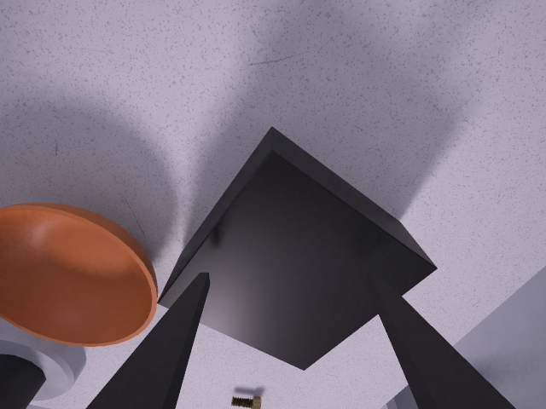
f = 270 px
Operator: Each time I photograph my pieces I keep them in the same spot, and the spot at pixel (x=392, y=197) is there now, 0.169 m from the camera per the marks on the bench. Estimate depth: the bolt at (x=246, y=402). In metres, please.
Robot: 0.265 m.
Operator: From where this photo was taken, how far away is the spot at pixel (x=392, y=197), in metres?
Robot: 0.169 m.
